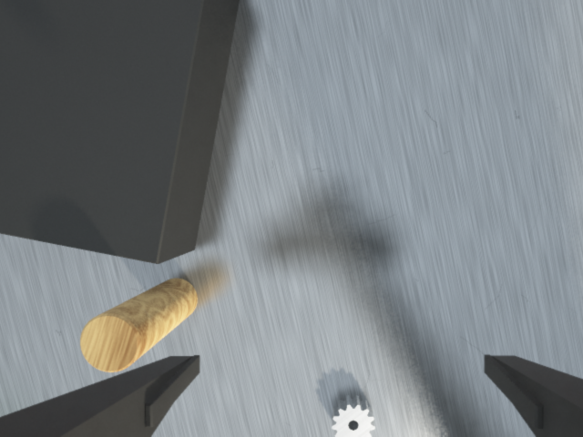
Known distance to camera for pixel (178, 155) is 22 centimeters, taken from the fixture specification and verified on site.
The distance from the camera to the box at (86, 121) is 22.2 centimeters.
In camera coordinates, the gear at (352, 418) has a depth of 26.5 centimeters.
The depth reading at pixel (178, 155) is 22 centimeters.
